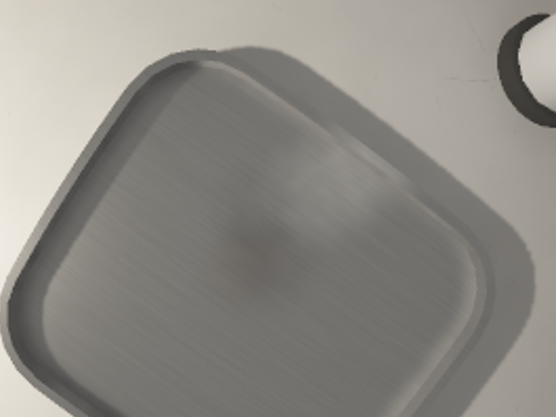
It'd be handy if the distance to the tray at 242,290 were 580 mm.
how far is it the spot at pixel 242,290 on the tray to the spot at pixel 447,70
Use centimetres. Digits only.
22
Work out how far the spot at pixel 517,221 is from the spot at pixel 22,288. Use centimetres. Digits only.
37.4
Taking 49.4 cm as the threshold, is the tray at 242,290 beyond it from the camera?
Nope.
